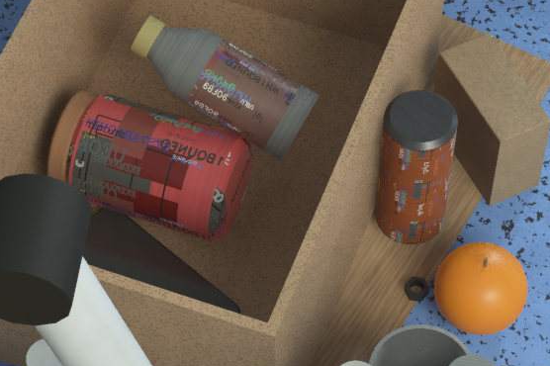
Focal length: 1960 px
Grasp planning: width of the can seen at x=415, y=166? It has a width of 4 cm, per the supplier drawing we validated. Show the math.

Physical span = 4.0 cm, as given
Answer: 4.0 cm
